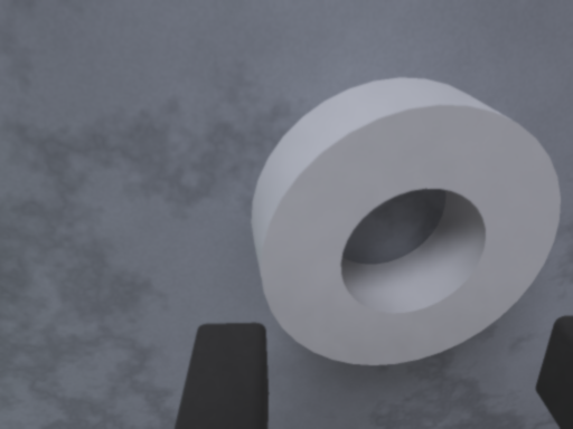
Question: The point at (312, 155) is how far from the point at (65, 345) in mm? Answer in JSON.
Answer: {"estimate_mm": 83}

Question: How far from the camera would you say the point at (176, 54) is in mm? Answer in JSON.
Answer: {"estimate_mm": 91}

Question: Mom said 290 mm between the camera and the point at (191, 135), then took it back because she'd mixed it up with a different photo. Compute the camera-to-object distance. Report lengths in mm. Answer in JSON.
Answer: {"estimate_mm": 99}

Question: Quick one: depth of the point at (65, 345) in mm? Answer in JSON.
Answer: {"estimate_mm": 122}

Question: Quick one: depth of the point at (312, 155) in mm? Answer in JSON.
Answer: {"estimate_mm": 87}

